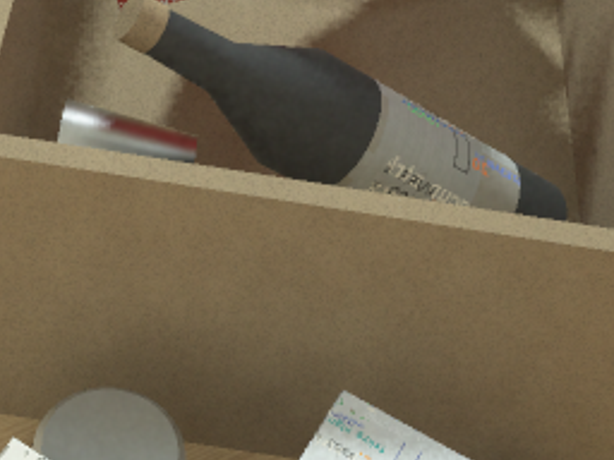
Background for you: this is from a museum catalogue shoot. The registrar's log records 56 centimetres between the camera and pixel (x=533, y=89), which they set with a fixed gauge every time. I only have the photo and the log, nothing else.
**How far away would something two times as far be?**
That comes to 112 centimetres.

